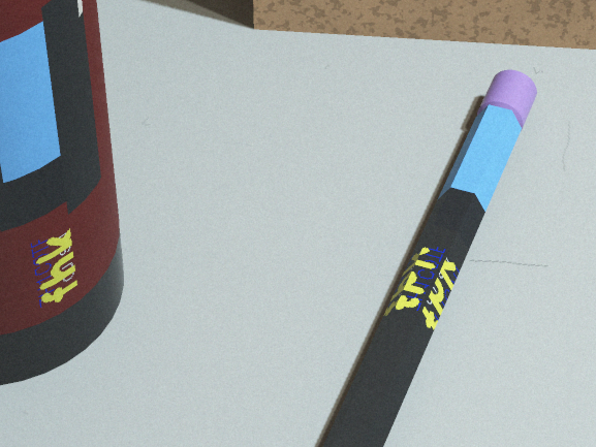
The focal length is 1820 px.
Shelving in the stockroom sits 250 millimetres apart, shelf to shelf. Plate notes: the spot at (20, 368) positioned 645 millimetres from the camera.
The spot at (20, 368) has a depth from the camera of 645 millimetres.
